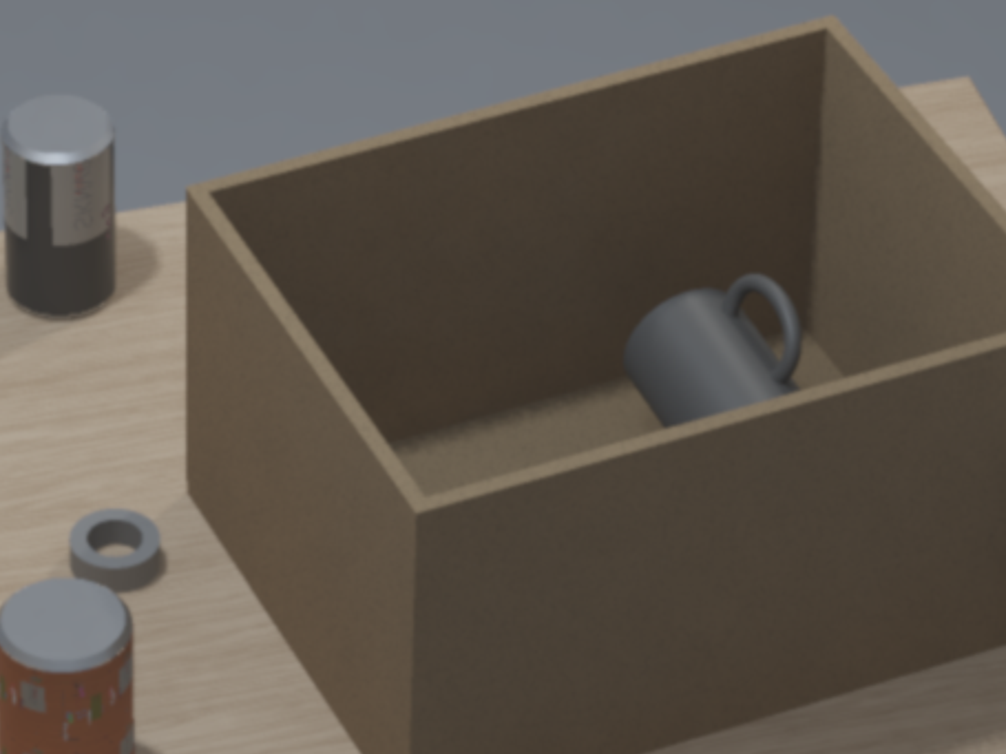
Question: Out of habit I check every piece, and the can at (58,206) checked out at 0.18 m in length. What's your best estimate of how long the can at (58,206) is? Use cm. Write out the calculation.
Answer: Actual size: about 18.0 cm (your figure)
So the length is 18.0 cm.
